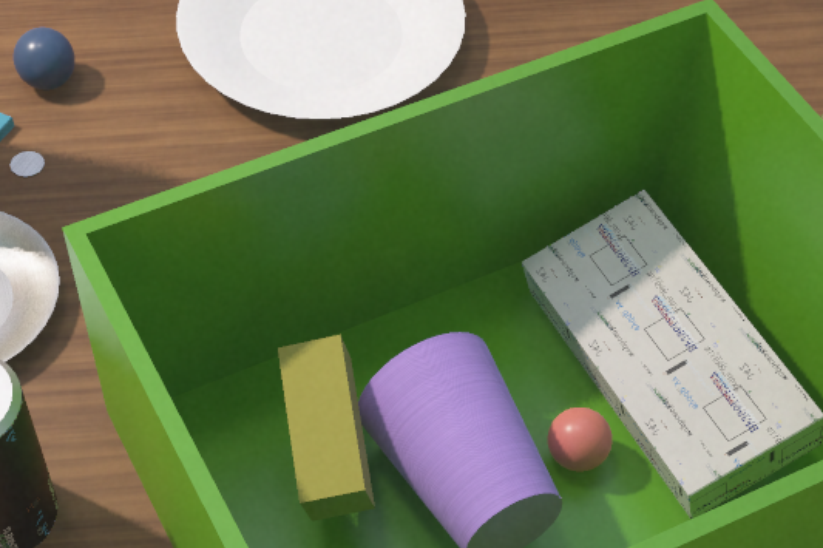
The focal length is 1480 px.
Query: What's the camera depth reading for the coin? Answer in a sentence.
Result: The depth at the coin is 101.7 centimeters.
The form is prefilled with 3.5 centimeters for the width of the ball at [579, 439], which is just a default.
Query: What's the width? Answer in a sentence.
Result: The physical width of the ball at [579, 439] comes out to 3.6 centimeters.
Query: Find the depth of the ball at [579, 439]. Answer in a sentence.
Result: The distance between the lens and the ball at [579, 439] is 85.5 centimeters.
